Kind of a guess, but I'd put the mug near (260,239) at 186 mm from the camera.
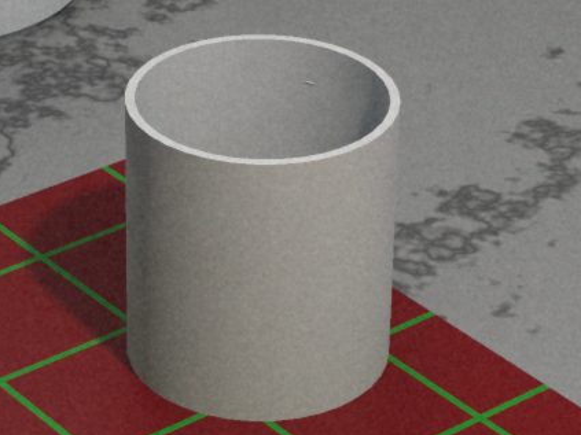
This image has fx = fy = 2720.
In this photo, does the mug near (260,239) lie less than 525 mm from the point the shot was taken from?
No
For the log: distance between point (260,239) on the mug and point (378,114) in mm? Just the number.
69
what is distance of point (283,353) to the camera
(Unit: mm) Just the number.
837
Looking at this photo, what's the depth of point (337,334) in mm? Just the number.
842
